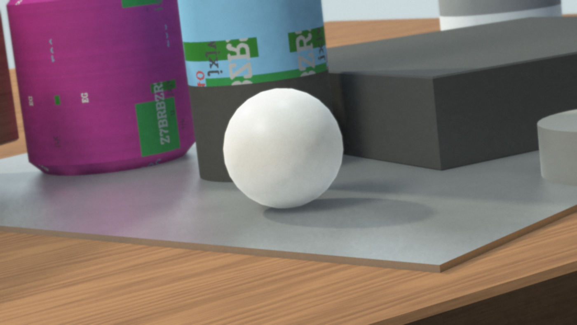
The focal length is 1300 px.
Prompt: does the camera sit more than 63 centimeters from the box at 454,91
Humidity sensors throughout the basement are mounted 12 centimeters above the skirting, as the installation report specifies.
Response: No

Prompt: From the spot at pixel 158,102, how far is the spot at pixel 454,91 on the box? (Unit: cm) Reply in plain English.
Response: Close to 15 centimeters.

